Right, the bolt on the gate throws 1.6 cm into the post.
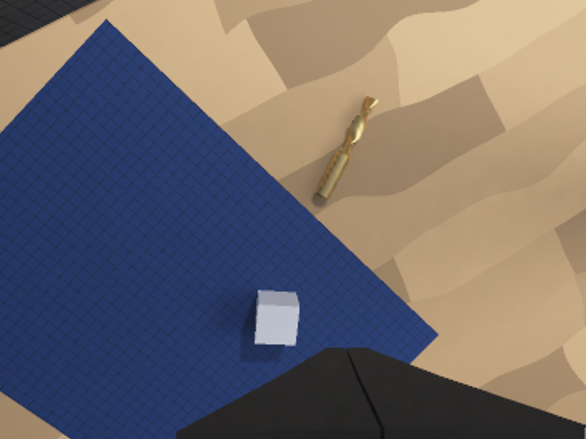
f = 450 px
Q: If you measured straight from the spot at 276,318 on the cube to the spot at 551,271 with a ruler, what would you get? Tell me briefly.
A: Just about 24 cm.
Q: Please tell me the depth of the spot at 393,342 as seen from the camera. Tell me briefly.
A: 38 cm or so.
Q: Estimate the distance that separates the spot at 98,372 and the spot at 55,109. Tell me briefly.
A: About 20 cm apart.
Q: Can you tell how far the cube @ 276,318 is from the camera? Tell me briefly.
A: Roughly 33 cm.
